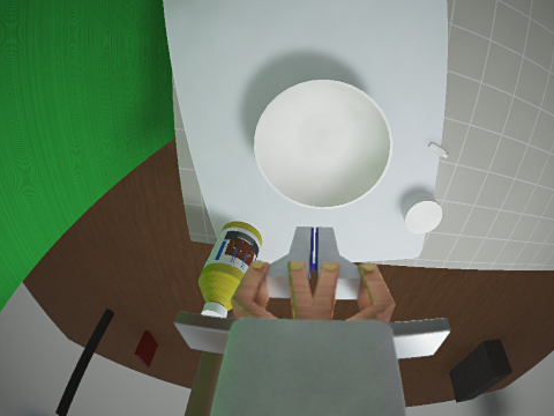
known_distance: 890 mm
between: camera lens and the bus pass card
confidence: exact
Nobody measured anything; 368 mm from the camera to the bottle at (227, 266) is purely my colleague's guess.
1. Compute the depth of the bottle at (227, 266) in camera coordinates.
328 mm
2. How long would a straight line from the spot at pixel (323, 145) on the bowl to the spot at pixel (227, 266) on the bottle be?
192 mm
